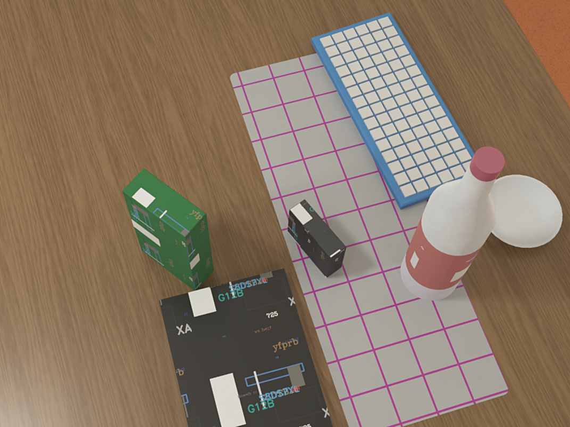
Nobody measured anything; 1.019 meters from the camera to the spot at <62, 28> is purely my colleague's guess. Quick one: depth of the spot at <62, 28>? around 1.216 meters
